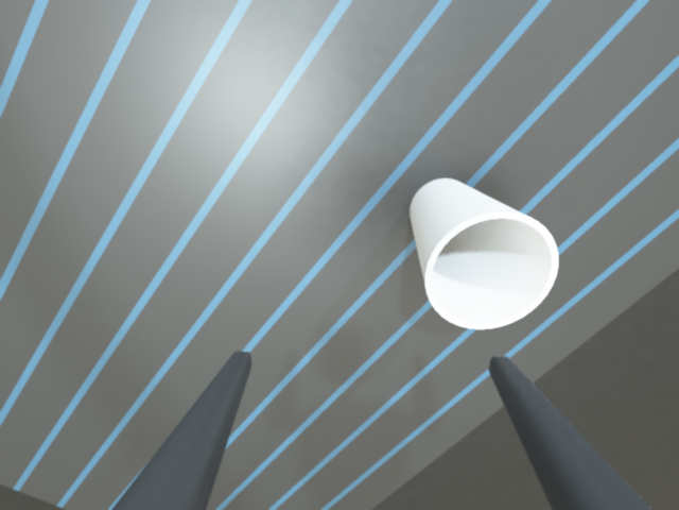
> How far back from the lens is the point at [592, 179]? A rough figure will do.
29 cm
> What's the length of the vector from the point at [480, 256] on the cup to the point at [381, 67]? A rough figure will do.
14 cm
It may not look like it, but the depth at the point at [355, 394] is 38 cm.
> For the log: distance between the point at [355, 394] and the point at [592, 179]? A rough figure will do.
27 cm
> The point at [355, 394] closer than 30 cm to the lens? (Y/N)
N
